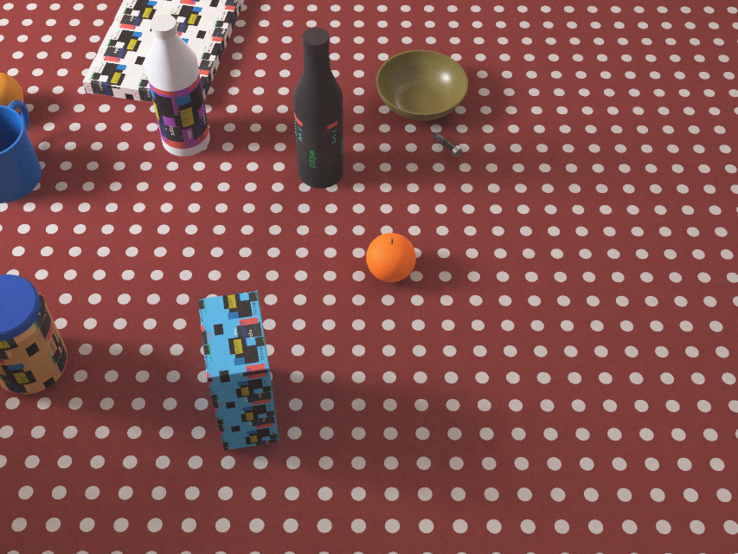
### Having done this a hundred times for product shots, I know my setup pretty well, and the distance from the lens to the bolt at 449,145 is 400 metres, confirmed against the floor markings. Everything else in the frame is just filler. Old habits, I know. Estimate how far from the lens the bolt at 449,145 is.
That 400 metres doesn't fit this picture. I'd estimate 1.327 metres.

